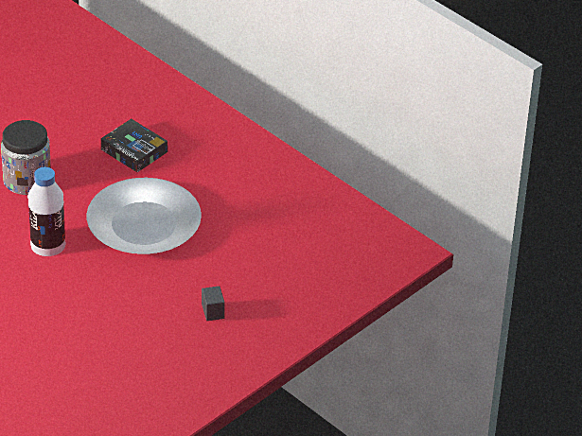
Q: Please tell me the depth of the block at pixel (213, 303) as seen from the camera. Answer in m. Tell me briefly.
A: Around 3.45m.
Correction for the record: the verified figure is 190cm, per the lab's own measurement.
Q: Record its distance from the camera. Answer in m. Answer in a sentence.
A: That's given as 1.9m.
